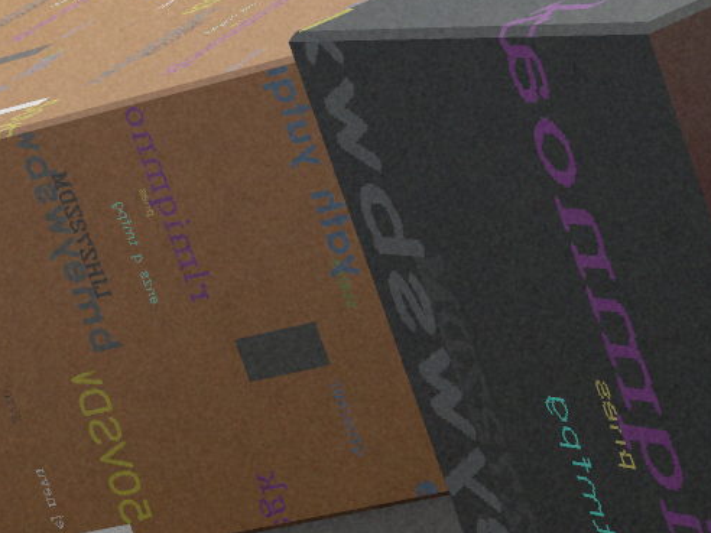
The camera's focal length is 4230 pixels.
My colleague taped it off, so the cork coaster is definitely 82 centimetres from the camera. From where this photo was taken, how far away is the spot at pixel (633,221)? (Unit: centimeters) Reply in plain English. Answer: The z-distance from the camera to the spot at pixel (633,221) is 36.3 centimetres.
